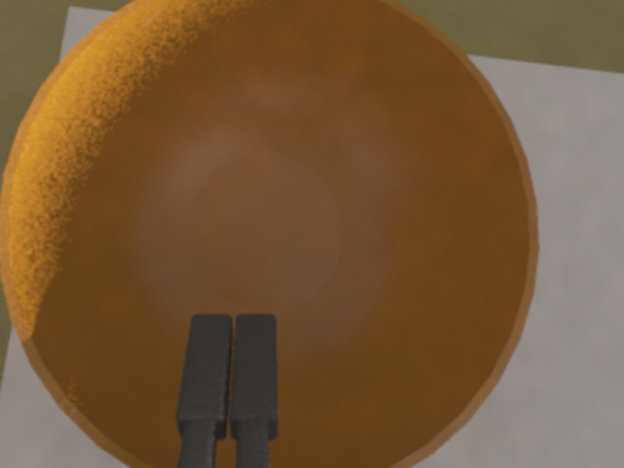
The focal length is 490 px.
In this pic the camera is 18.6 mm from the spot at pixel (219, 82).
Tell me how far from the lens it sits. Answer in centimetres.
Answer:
18.6 mm can't be right. It looks like about 18.6cm.
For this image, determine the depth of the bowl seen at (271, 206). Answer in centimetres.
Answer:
roughly 20.3cm
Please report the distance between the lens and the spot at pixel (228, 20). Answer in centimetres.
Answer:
roughly 16.6cm
